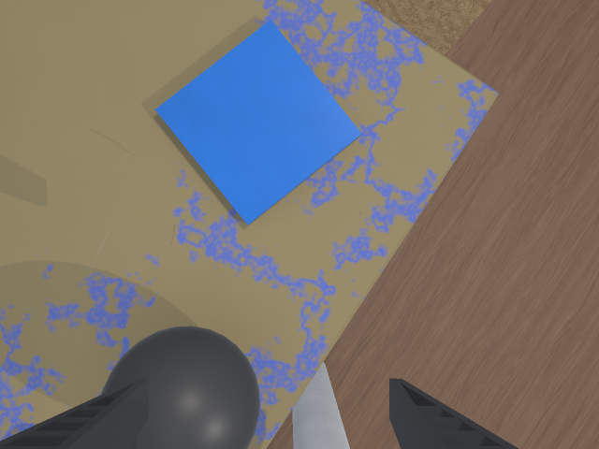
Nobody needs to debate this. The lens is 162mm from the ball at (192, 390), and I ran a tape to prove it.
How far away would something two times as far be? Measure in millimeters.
324mm

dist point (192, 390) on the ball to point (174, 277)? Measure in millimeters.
about 74mm

